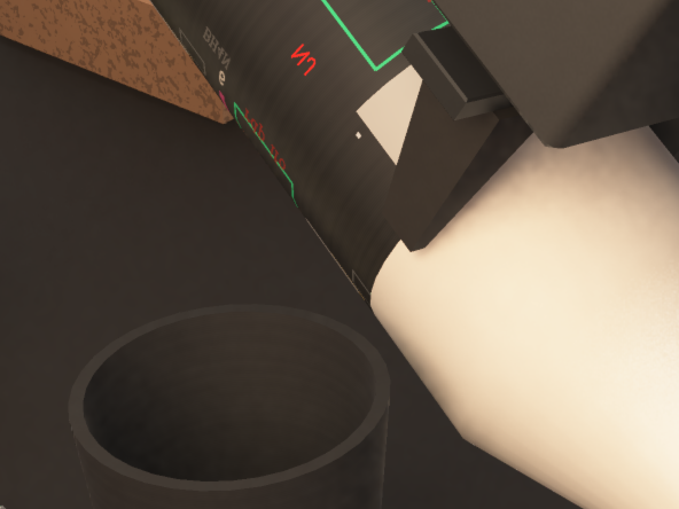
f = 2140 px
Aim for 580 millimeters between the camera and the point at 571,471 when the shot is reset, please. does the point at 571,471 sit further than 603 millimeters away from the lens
no
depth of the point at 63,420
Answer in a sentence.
Its depth is about 611 millimeters.
